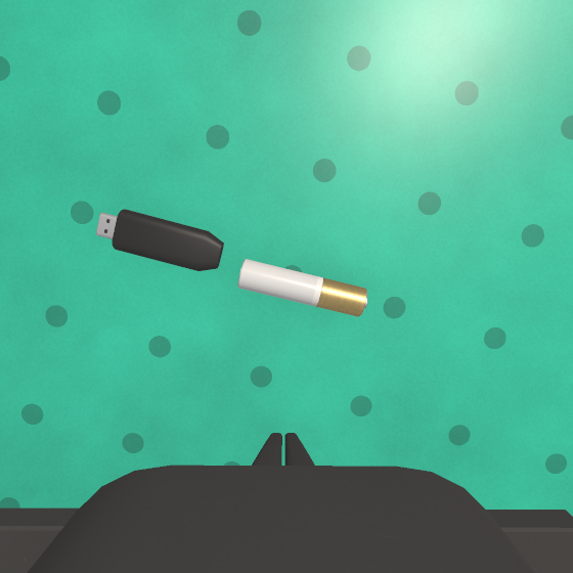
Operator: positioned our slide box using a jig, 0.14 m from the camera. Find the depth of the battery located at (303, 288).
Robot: Its depth is about 0.133 m.
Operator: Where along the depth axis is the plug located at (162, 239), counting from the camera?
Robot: Roughly 0.134 m.
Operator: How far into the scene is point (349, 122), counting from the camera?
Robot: Point (349, 122) sits about 0.137 m away.
